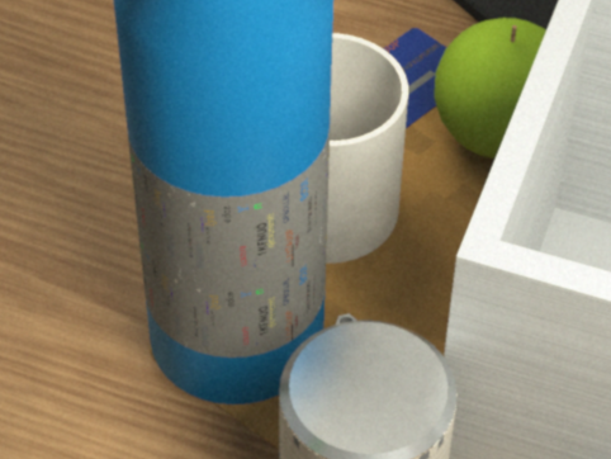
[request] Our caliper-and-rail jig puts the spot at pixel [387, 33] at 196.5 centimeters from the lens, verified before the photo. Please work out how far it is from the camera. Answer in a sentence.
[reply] The depth of the spot at pixel [387, 33] is 196.5 centimeters.
